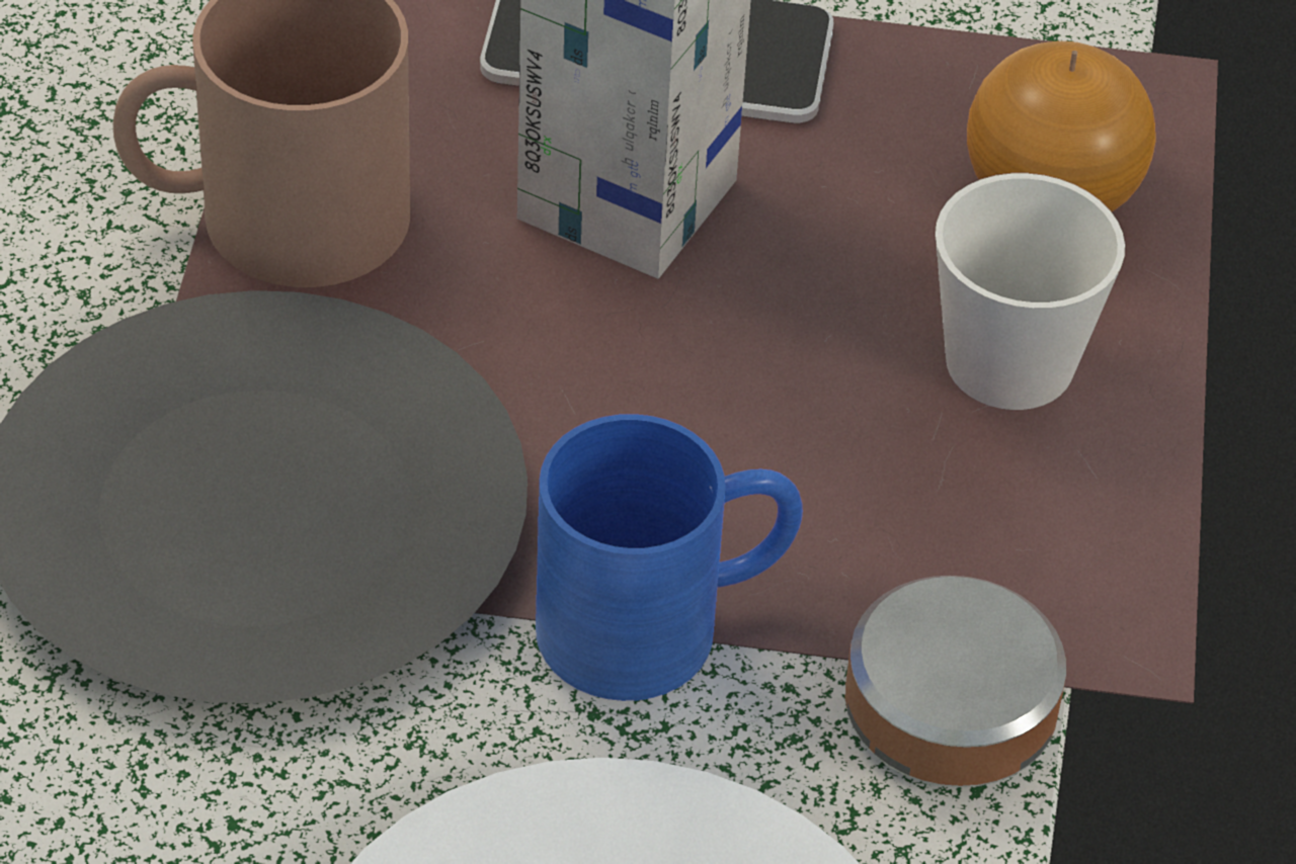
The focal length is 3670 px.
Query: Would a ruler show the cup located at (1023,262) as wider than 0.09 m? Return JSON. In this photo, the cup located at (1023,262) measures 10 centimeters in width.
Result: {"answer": true}
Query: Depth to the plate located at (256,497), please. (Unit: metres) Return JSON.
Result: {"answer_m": 2.09}
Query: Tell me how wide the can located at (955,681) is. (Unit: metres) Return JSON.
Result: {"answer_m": 0.12}
